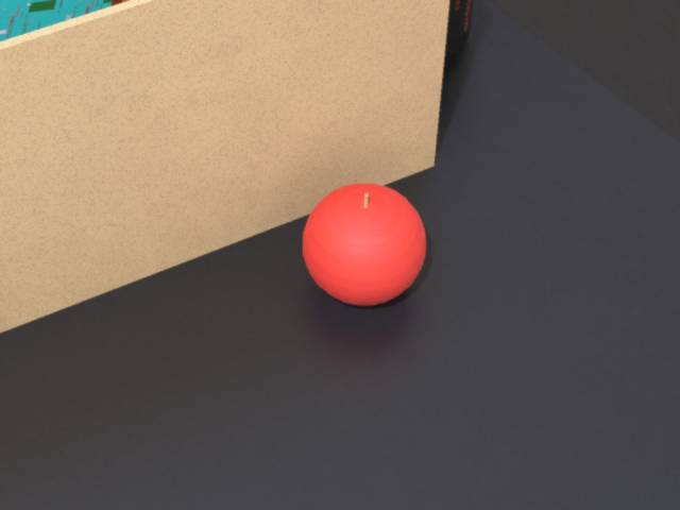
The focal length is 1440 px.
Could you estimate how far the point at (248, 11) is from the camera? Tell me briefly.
Roughly 31.8 inches from the viewpoint.
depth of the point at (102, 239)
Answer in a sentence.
I'd estimate 34.7 inches.
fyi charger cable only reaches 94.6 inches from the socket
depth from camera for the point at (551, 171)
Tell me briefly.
Roughly 39.1 inches.
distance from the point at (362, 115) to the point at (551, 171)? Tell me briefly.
Roughly 6.1 inches.
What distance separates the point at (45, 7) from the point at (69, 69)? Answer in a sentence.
My estimate is 6.7 inches.
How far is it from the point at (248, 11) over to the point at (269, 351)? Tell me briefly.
roughly 8.4 inches
